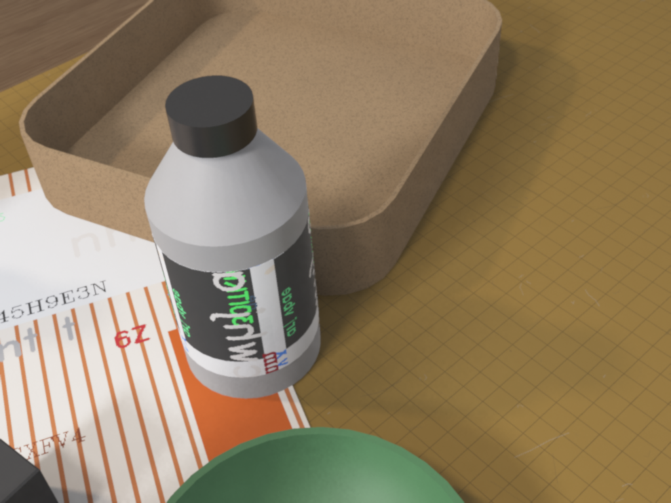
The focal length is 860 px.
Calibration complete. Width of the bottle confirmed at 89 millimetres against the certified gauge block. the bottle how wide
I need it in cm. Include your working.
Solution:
Physical size ≈ 8.9 cm (your figure)
No estimate is needed, so the answer is 8.9 cm.
